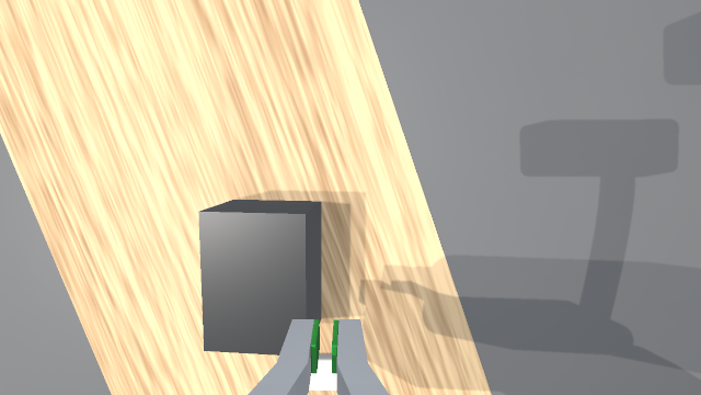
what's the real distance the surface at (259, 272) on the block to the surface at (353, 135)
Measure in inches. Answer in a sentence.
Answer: The surface at (259, 272) on the block and the surface at (353, 135) are 3.4 inches apart.
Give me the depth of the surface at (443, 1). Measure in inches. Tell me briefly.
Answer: The surface at (443, 1) is at a depth of 8.3 inches.
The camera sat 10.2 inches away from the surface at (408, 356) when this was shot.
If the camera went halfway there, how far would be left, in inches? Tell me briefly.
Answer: It works out to 5.1 inches.
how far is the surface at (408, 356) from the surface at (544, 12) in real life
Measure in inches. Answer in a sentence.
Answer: Measured point to point, the surface at (544, 12) and the surface at (408, 356) are 8.5 inches apart.
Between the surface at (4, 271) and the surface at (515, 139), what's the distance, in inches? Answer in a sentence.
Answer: From the surface at (4, 271) to the surface at (515, 139) it is 13.5 inches.
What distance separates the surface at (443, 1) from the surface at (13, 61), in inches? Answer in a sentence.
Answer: The direct distance between the surface at (443, 1) and the surface at (13, 61) works out to 10.5 inches.
